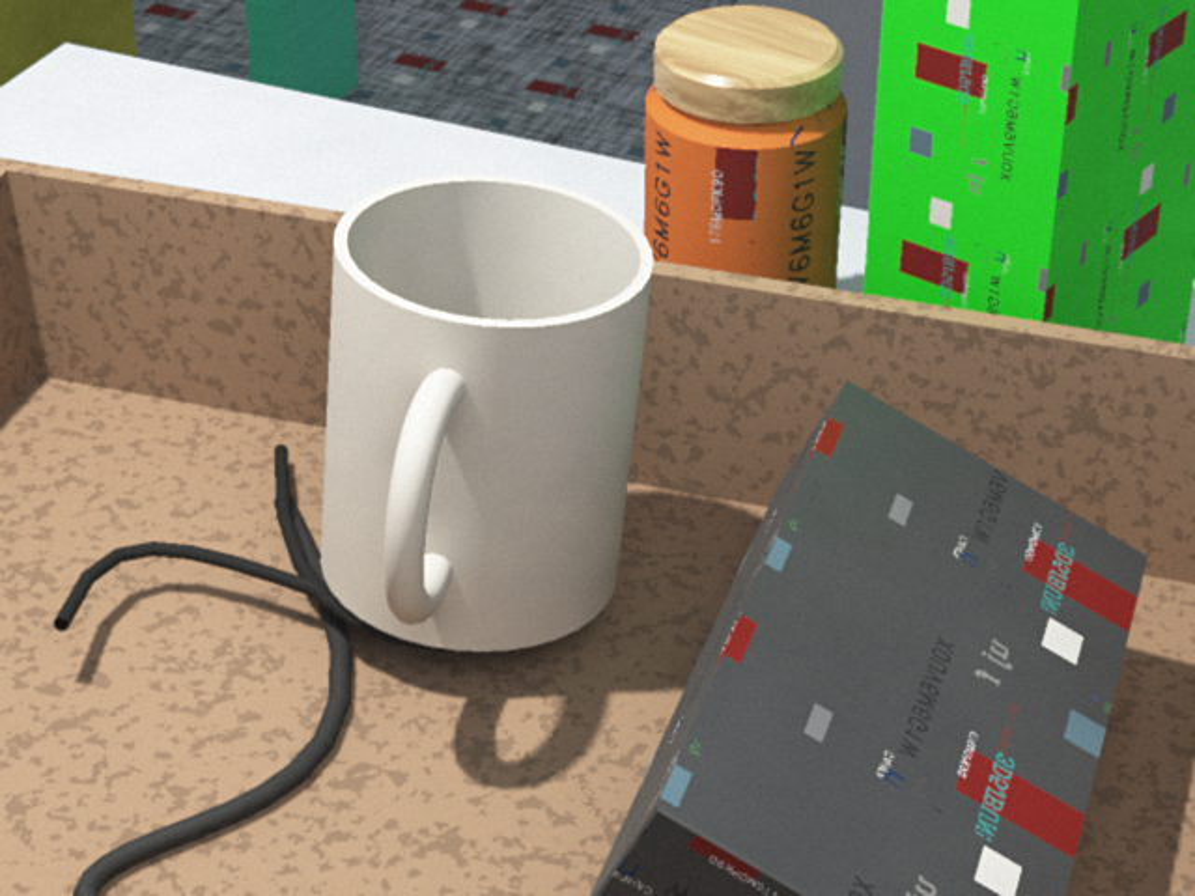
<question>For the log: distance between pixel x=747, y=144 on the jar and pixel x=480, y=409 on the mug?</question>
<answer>16 cm</answer>
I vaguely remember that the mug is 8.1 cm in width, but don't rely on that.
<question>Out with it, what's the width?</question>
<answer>7.9 cm</answer>
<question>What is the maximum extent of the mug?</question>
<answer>12.6 cm</answer>
